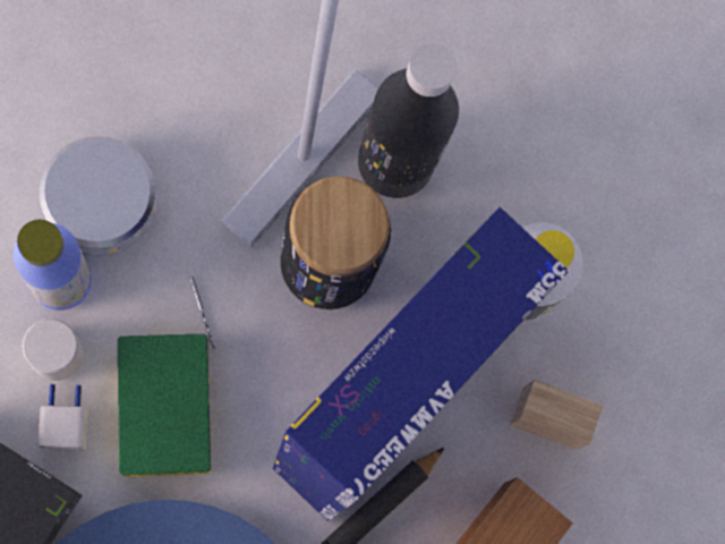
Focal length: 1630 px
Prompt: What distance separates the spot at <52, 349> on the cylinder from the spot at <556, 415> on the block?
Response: 14.4 in

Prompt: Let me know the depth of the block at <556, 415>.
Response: 46.5 in

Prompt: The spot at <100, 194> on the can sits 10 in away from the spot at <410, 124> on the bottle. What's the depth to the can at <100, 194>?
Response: 47.5 in

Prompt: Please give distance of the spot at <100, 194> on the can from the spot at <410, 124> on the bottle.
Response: 10 in

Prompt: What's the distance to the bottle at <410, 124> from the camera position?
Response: 43.3 in

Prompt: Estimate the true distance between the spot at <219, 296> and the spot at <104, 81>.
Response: 7.5 in

